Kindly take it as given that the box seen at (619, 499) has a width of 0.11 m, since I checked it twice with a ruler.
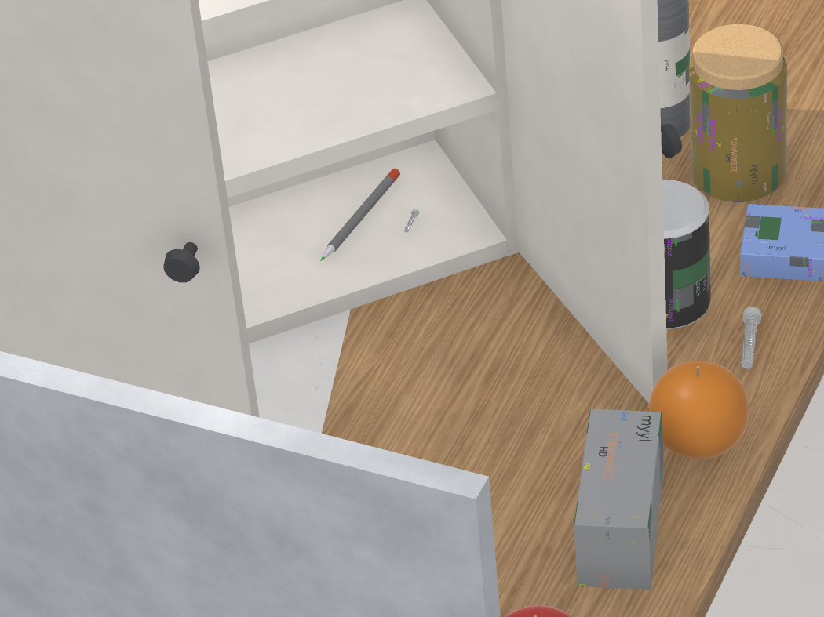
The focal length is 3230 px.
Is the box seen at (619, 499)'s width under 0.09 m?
no
